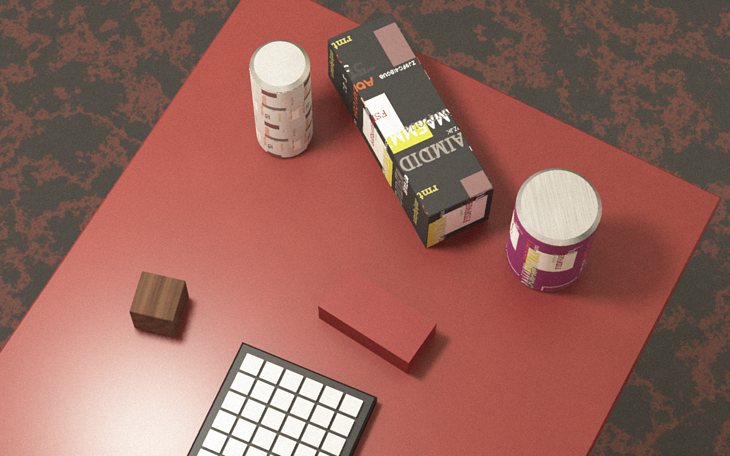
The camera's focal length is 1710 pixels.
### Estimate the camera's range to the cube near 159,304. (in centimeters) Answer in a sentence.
Its depth is about 150 centimeters.

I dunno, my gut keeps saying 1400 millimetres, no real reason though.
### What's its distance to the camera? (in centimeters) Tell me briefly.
About 150 centimeters from the camera.

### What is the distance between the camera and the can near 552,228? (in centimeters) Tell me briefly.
Roughly 145 centimeters.

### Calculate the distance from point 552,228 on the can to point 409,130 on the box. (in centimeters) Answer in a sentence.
The distance is about 17 centimeters.

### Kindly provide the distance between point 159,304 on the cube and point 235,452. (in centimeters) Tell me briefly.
Straight line: 15 centimeters.

